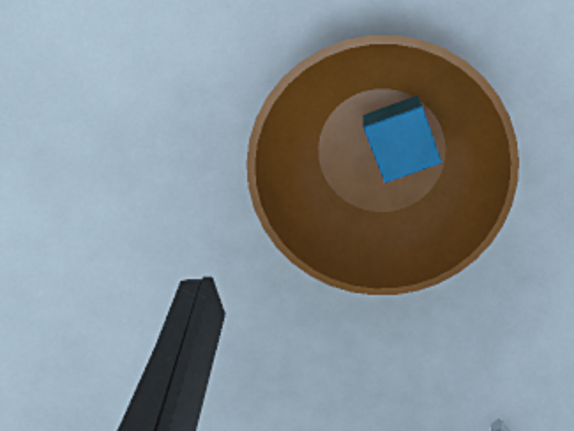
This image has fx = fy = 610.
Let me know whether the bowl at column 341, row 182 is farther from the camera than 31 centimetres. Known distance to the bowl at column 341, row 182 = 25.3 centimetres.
No
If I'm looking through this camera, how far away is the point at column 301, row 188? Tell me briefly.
The camera is 24.9 centimetres from the point at column 301, row 188.
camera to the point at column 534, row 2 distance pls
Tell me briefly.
It's 22 centimetres away.
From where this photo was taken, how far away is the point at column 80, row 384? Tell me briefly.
30.9 centimetres.
